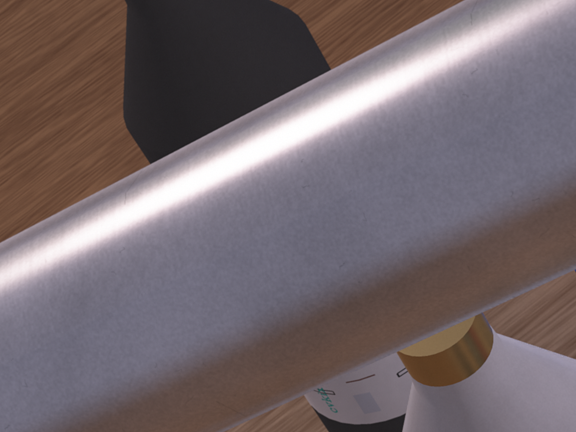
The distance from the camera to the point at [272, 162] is 50.4 centimeters.
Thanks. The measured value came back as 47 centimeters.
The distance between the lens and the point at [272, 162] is 47 centimeters.
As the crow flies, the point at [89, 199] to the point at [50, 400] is 4.7 centimeters.
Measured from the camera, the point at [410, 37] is 47.2 centimeters away.
